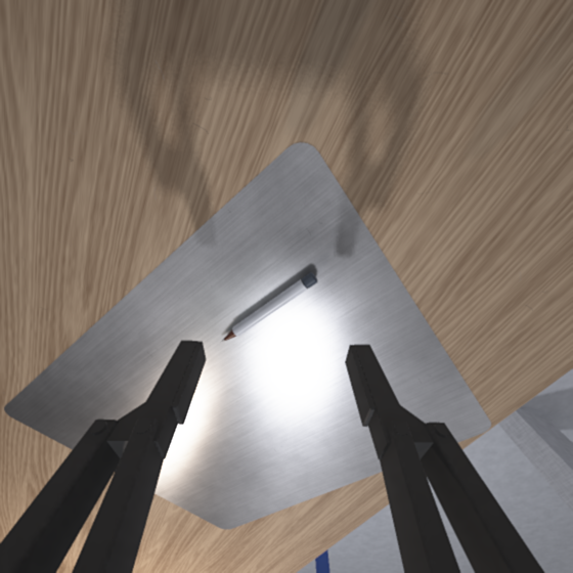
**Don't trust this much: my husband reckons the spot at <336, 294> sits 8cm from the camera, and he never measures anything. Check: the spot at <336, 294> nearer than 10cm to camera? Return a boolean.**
false

